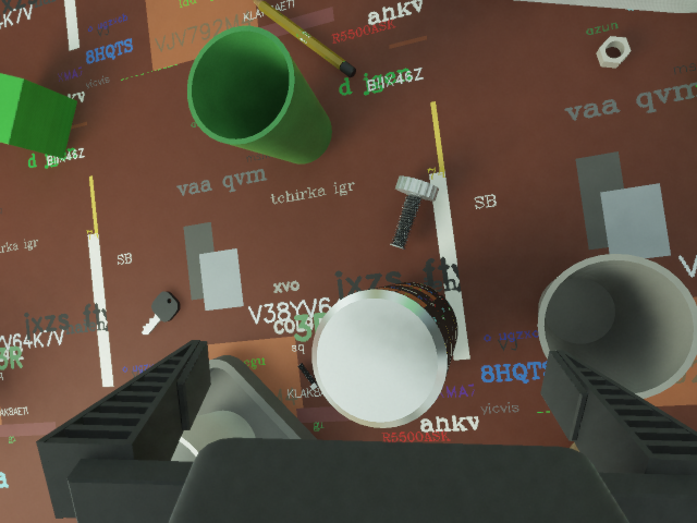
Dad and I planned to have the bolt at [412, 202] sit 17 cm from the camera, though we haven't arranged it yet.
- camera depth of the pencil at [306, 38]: 35.8 cm
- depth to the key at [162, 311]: 39.2 cm
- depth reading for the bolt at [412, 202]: 32.5 cm
